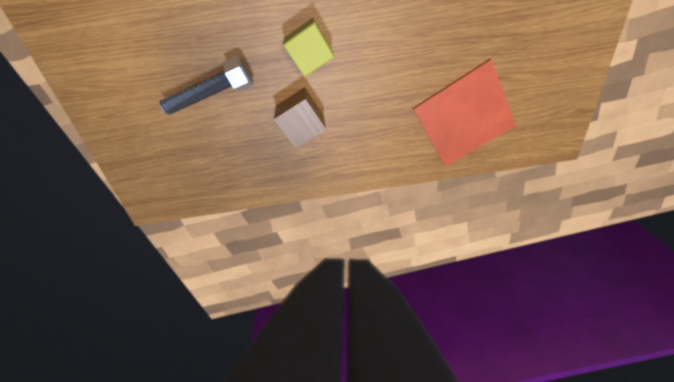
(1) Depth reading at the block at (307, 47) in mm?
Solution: Approximately 281 mm.
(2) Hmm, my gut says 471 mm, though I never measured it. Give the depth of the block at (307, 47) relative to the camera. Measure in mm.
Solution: Approximately 281 mm.
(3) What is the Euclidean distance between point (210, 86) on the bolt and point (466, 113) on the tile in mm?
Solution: Approximately 260 mm.
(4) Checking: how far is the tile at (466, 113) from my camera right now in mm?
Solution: Approximately 361 mm.
